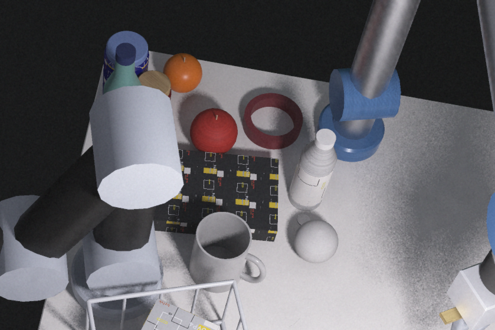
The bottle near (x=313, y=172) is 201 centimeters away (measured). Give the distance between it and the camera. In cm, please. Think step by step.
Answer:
Distance from the camera: about 201.0 cm (given)
There's nothing to calculate: the depth is 201.0 cm.
